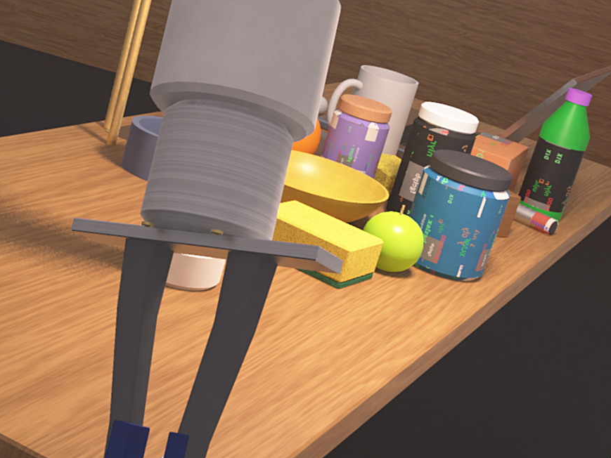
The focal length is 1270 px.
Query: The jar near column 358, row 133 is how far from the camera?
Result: 1424 millimeters
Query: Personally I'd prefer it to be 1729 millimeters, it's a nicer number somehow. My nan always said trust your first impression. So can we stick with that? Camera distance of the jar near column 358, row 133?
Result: 1424 millimeters
